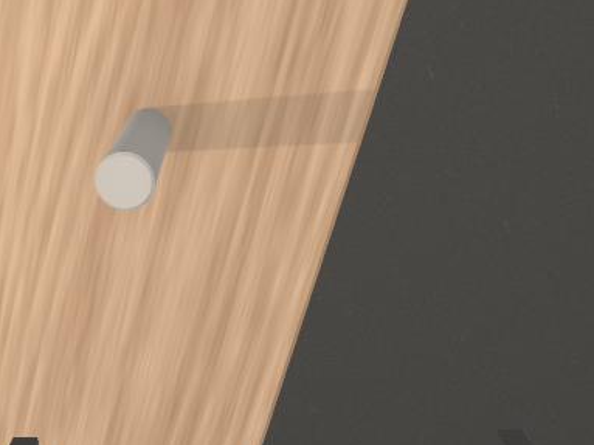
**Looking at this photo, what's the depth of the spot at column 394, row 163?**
Approx. 45 in.

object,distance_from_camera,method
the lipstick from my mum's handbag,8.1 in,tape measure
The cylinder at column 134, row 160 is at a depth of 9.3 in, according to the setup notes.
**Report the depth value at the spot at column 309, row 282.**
Approx. 13.6 in.

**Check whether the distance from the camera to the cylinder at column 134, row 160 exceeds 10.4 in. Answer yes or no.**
No.

